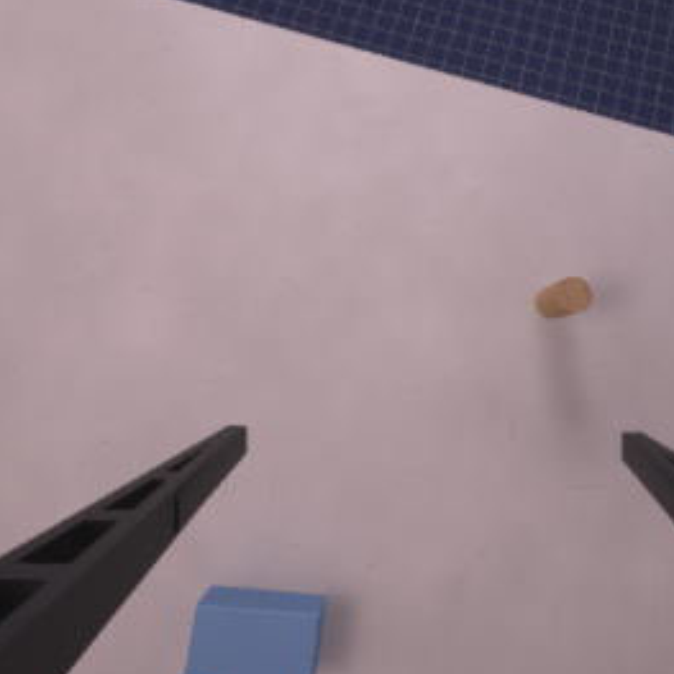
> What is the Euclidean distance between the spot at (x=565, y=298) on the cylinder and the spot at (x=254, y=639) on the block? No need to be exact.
20 cm
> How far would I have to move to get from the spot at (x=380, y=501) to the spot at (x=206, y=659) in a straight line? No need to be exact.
9 cm
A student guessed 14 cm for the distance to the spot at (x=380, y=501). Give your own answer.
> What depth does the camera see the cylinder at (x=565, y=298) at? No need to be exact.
22 cm
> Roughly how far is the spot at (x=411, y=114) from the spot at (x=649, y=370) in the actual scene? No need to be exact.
20 cm
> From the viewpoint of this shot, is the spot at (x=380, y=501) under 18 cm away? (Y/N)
N
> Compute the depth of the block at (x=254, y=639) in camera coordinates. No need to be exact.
26 cm
